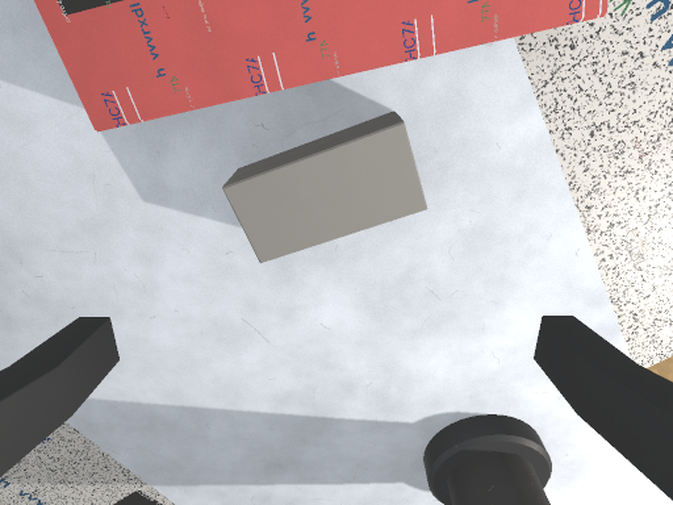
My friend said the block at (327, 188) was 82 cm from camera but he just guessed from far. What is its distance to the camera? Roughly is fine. 17 cm
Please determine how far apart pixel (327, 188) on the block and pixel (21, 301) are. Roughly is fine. 21 cm
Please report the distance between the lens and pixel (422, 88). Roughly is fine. 19 cm
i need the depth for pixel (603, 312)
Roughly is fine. 24 cm
